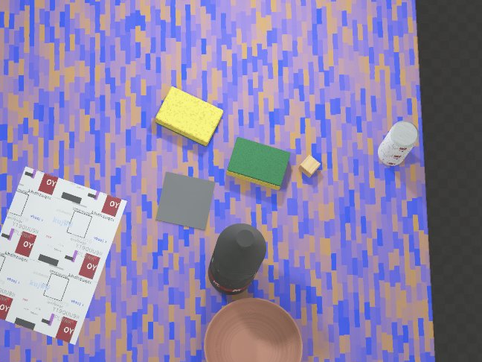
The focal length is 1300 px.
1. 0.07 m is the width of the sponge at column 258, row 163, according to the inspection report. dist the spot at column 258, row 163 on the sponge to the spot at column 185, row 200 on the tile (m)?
0.14
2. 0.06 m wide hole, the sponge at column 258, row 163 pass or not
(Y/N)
N.
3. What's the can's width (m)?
0.05
